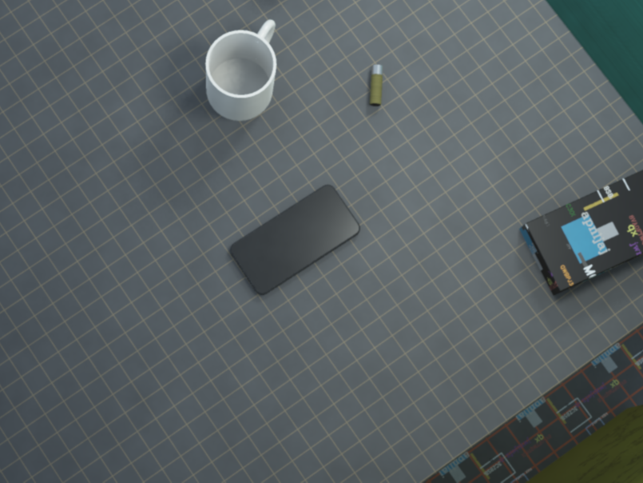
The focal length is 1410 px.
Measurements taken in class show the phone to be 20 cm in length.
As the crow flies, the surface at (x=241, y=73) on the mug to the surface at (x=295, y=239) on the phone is 29 cm.
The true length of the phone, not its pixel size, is 20 cm.
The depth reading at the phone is 227 cm.
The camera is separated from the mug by 234 cm.
